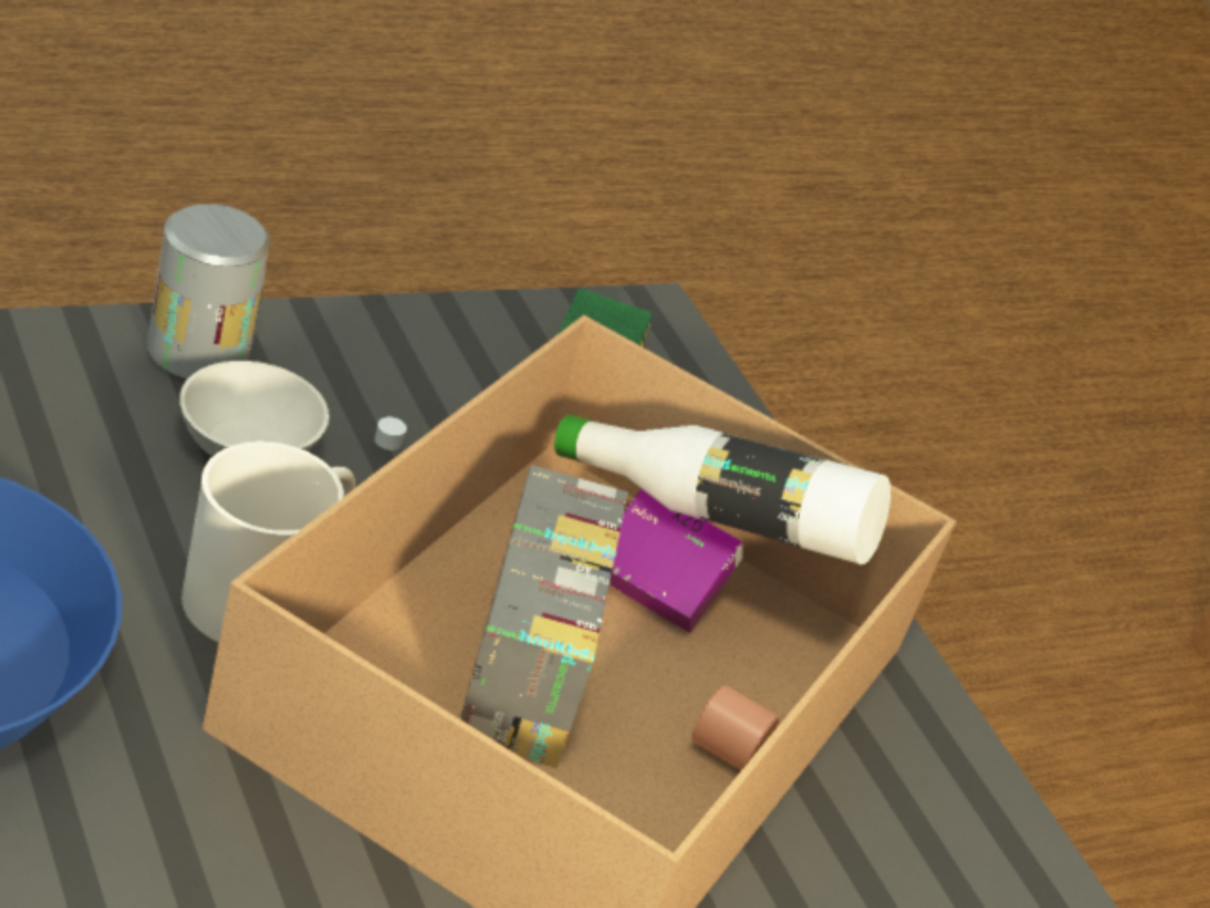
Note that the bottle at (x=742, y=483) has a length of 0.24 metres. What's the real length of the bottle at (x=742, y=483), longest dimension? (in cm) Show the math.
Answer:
True size = 24.0 cm (from the question)
No estimate is needed, so the answer is 24.0 cm.
